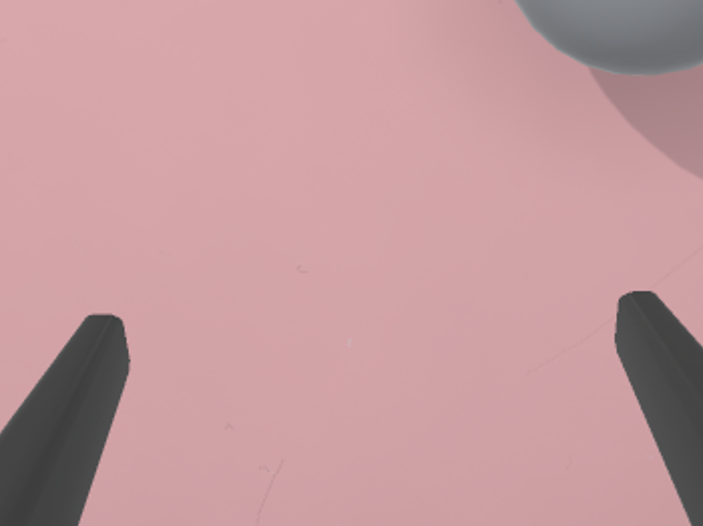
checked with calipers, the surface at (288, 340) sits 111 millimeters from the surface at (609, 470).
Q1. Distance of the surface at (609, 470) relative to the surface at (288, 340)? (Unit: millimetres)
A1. 111

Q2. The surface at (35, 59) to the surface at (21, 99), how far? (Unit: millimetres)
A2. 13

